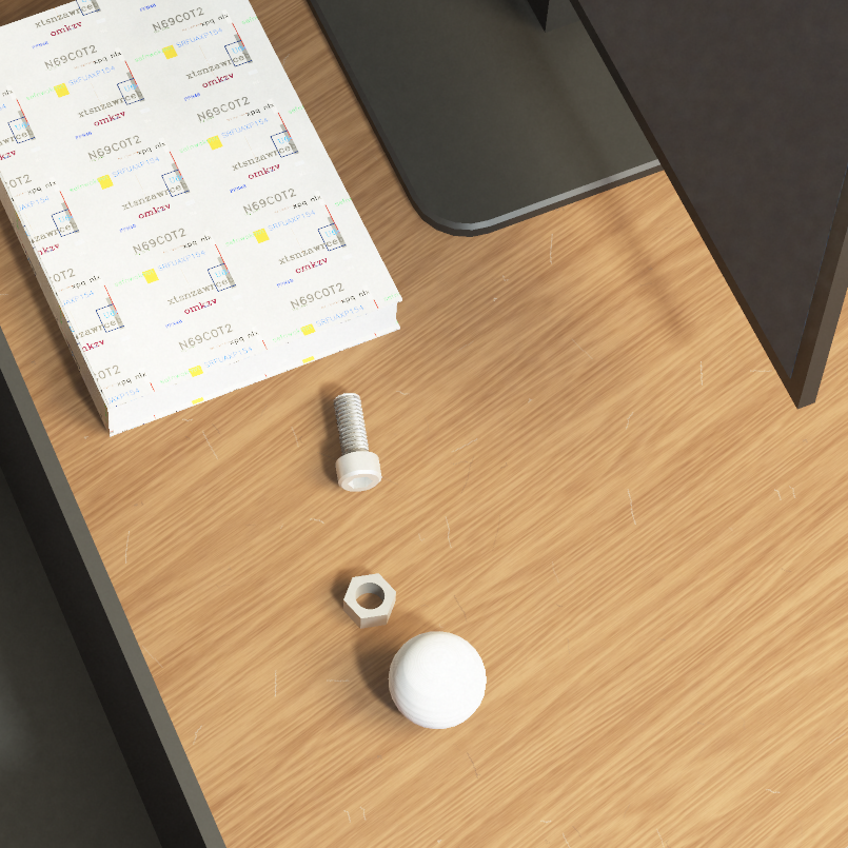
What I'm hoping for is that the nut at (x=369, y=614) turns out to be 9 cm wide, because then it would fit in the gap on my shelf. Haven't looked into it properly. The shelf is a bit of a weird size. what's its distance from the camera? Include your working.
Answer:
Physical span ≈ 2.2 cm
Edge pixels: (344, 604), (395, 597)
Span in the image = √((395 − 344)² + (604 − 597)²) = 51 px
Focal length ≈ 3740 px
Distance = focal length × physical span / span in the image = 3740 × 2.2 / 51 = 161.3 cm
